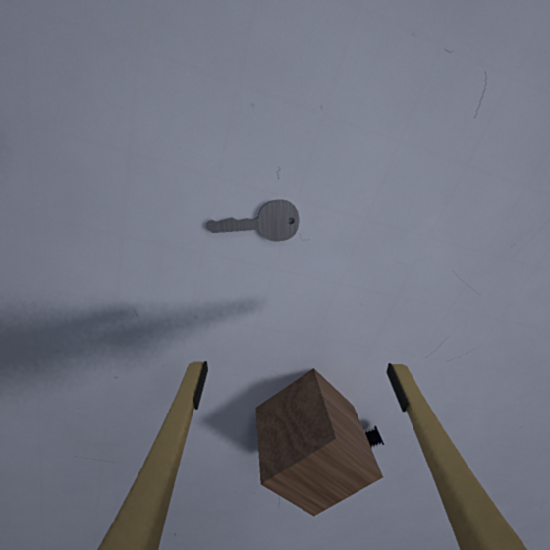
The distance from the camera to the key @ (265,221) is 0.171 m.
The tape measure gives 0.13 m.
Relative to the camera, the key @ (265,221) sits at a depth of 0.13 m.
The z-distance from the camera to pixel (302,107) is 0.115 m.
